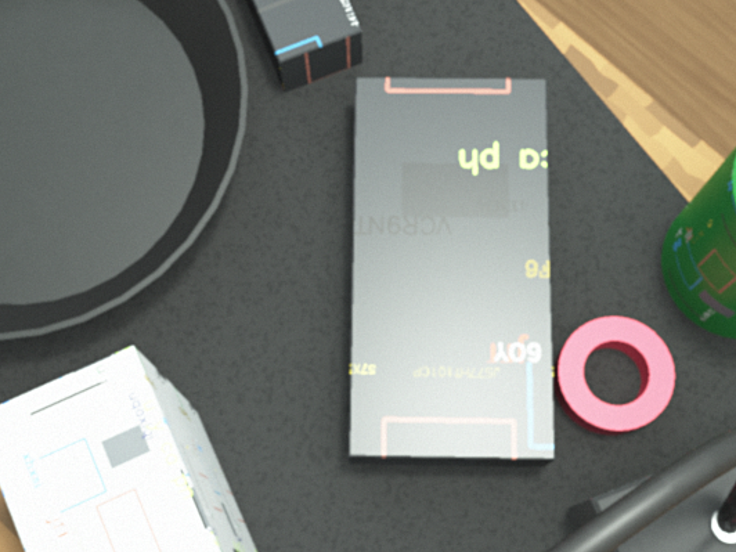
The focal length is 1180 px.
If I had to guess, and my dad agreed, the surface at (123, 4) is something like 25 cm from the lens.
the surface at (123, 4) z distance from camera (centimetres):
63.3
